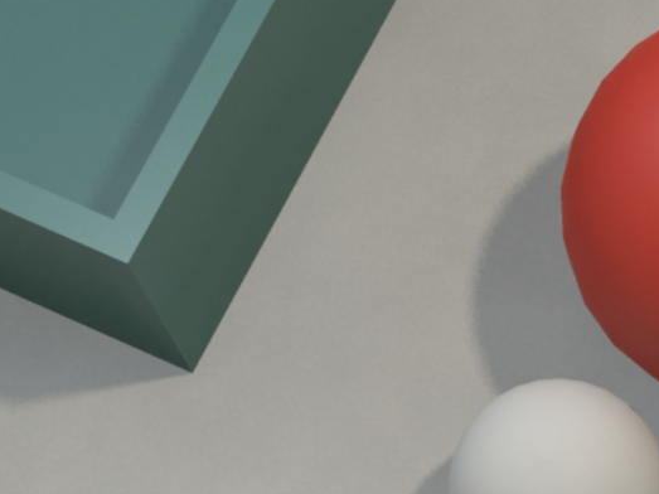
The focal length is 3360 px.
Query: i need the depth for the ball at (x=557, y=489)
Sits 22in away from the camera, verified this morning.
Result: 22in
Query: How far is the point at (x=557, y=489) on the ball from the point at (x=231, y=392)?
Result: approx. 3.2in
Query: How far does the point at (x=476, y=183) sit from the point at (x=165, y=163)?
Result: approx. 2.9in
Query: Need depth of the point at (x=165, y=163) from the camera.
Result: approx. 22.6in
